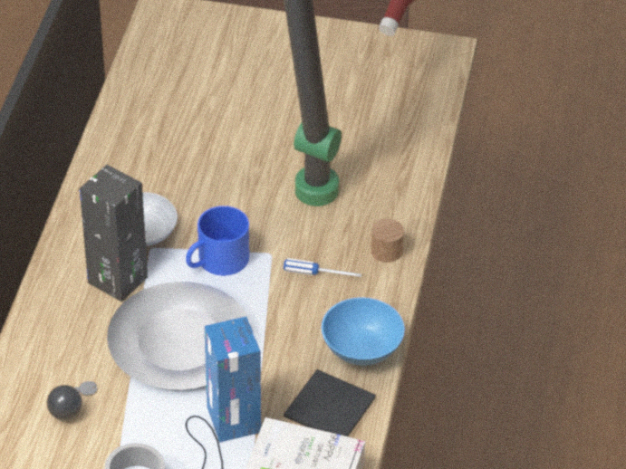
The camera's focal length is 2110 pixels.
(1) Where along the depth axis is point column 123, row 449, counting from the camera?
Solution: 10.5ft.
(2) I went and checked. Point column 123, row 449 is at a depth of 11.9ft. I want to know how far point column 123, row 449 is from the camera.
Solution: 11.9ft.
